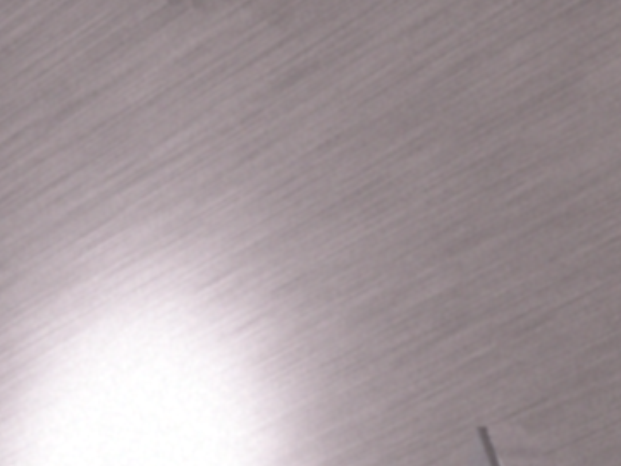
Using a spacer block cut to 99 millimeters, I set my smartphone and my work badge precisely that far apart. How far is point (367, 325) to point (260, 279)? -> About 69 millimeters.
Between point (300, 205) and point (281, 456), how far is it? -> My estimate is 177 millimeters.
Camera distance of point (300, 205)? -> 446 millimeters or so.
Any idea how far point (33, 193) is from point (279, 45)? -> Roughly 148 millimeters in a straight line.
